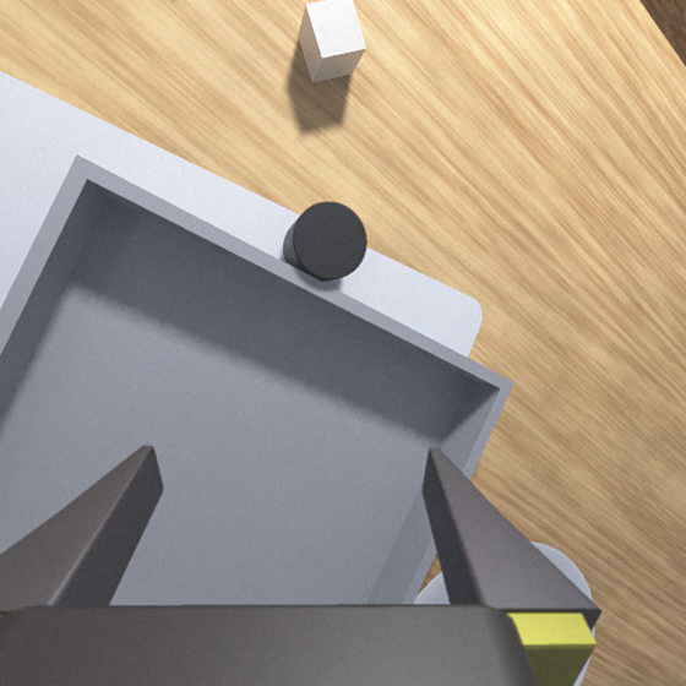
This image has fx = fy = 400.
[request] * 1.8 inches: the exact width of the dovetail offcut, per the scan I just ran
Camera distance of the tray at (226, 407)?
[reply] Approx. 9.4 inches
